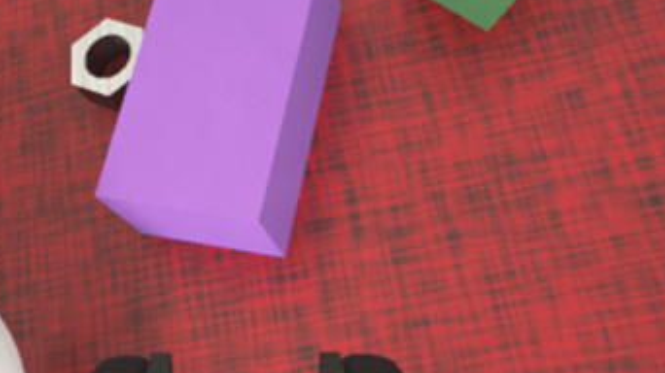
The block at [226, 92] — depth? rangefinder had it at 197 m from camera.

About 197 millimeters, going by the photo. Is 197 m a typo?

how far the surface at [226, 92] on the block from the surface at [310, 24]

approximately 31 millimeters

